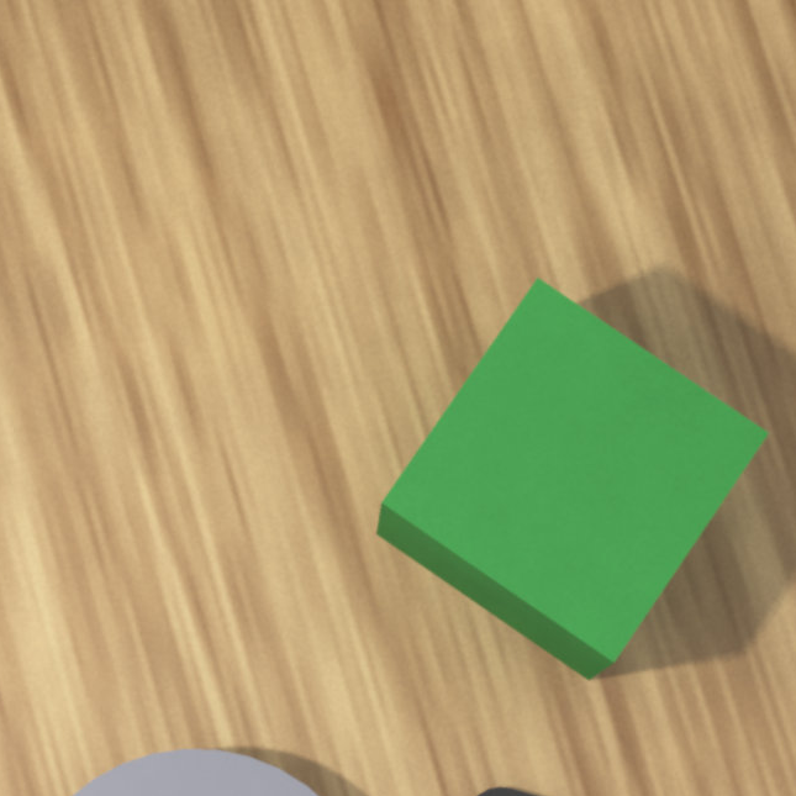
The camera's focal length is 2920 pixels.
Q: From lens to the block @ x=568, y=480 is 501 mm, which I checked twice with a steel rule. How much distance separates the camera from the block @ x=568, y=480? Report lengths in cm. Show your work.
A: Distance ≈ 50.1 cm (as stated)
No estimate is needed, so the answer is 50.1 cm.
